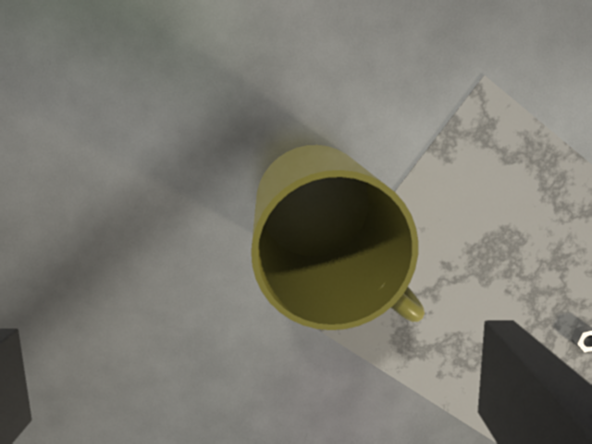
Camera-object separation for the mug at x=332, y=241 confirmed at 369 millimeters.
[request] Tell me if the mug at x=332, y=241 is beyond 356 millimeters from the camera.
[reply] Yes
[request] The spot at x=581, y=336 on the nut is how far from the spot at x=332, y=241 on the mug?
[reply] 220 millimeters
